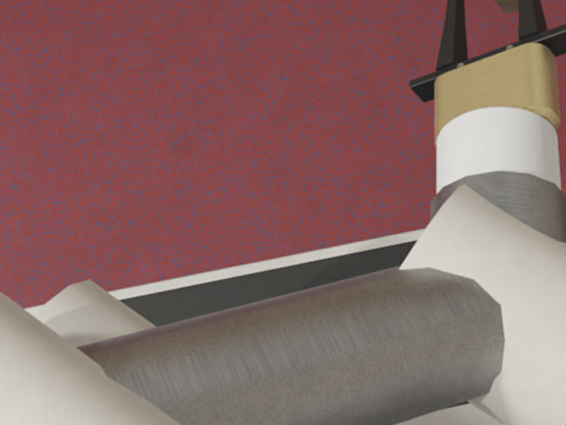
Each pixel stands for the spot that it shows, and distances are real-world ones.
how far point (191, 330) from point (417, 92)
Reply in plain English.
Straight line: 0.3 meters.
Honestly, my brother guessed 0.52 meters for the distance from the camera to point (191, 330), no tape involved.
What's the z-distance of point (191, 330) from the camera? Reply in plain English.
I'd say 0.504 meters.
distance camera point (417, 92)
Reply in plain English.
I'd estimate 0.735 meters.
